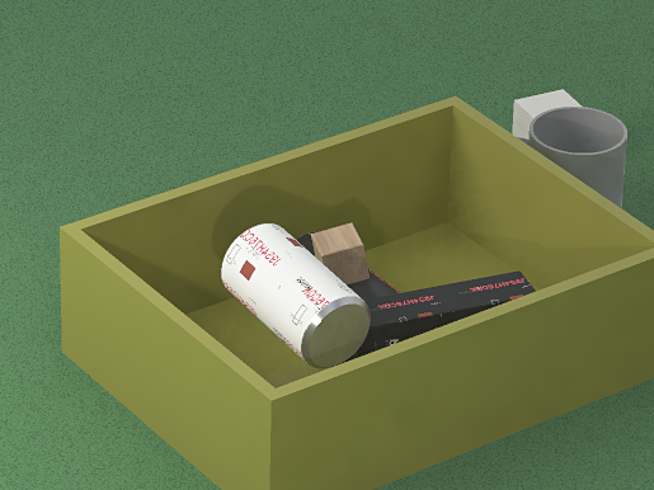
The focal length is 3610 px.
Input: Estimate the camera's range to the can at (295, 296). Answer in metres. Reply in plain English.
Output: I'd estimate 2.82 meters.
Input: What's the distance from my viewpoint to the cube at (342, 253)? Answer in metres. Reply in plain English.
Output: Looks like 2.96 meters.
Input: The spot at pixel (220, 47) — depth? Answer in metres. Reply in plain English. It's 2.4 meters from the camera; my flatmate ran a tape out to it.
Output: From what you told me, 2.4 meters.
